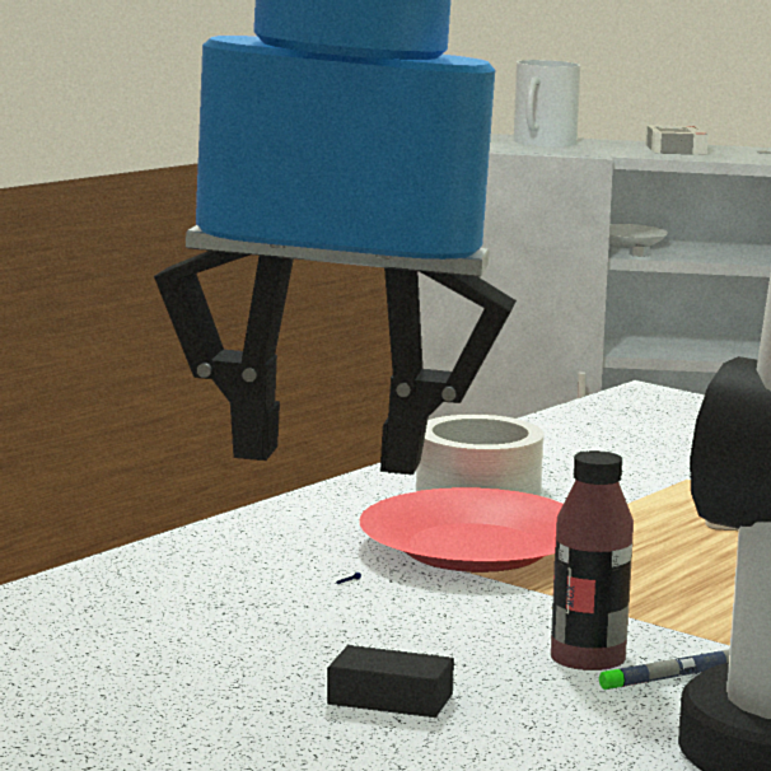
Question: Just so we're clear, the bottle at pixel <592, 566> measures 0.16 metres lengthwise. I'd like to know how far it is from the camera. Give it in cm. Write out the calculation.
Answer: Real size ≈ 16.0 cm (your figure)
Edges: (587, 670), (598, 451)
Apparent size = √((598 − 587)² + (670 − 451)²) = 219 px
Focal length ≈ 2080 px
Distance = focal length × real size / apparent size = 2080 × 16.0 / 219 = 152.0 cm
